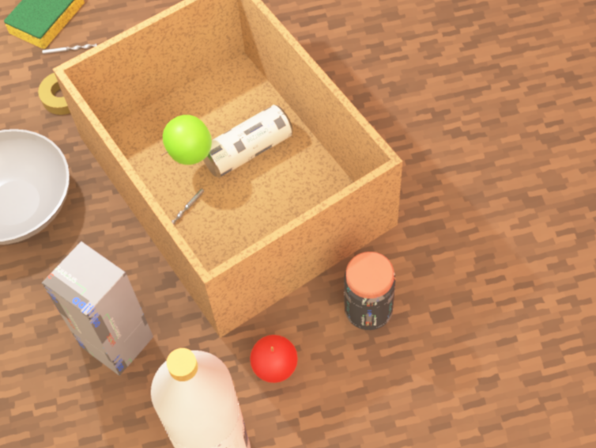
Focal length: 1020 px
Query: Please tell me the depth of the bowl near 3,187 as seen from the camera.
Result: 151.7 centimeters.
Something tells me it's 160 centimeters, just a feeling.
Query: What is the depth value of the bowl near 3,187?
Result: 151.7 centimeters.
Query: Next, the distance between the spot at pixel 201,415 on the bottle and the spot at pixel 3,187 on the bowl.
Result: 60.4 centimeters.
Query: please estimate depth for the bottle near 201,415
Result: 108.3 centimeters.
